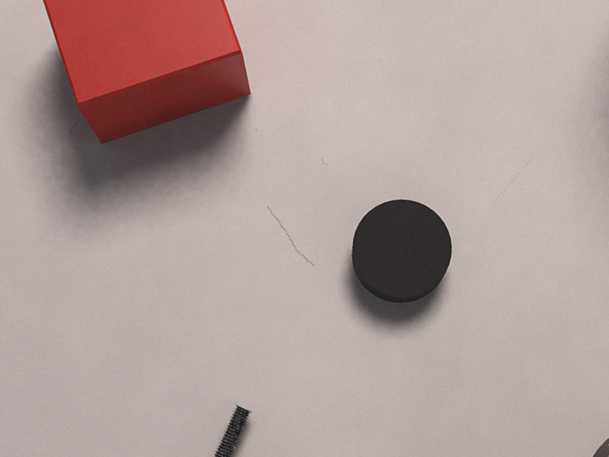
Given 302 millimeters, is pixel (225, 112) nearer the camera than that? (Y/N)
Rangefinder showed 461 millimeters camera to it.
N.

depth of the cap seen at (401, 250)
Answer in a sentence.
That's 434 millimeters.

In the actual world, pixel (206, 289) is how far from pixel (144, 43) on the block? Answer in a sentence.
I get 92 millimeters.

